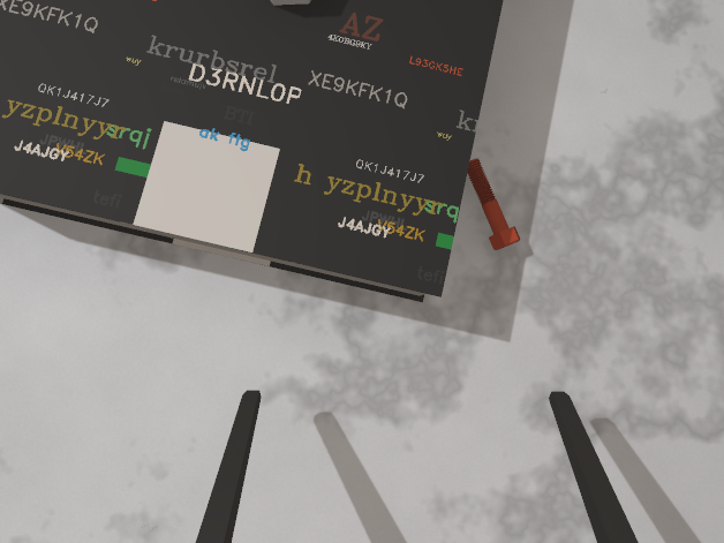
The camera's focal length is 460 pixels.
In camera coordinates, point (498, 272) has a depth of 0.17 m.
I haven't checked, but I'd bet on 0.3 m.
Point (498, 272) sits 0.17 m from the camera.
